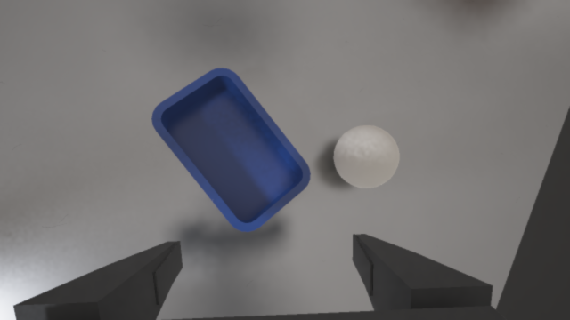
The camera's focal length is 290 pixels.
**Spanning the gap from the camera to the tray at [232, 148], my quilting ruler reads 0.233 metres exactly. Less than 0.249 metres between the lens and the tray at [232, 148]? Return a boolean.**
True

